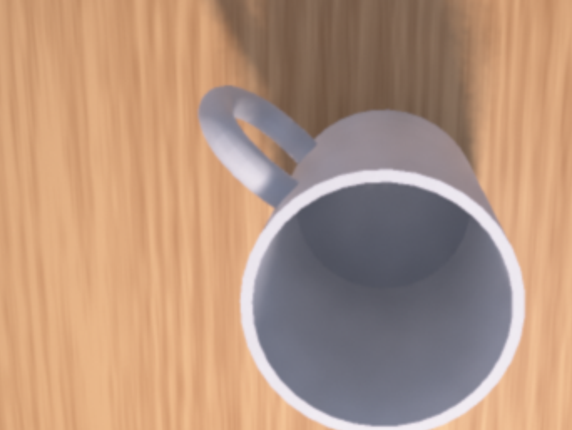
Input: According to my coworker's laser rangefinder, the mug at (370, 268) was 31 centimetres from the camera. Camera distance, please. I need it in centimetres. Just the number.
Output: 31
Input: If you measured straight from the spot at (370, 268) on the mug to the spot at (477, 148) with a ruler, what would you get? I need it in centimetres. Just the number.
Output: 6.2
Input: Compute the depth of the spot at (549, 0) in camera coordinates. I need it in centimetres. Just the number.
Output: 27.9
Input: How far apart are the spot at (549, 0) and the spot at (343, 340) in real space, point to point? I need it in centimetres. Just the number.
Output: 14.2
